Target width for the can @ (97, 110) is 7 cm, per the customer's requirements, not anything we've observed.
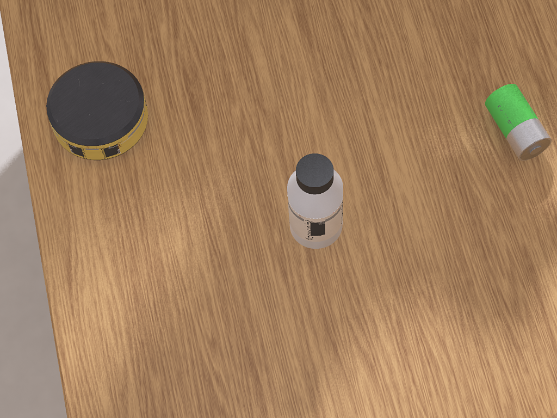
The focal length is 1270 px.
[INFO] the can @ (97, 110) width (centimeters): 8
